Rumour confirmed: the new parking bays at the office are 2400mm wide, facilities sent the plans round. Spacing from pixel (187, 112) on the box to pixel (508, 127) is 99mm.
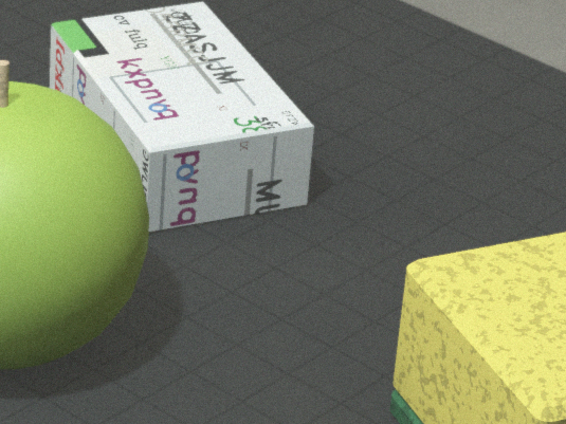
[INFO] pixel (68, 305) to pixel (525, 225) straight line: 144mm
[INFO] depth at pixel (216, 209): 615mm
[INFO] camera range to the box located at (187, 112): 614mm
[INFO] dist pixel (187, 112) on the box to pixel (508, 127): 99mm
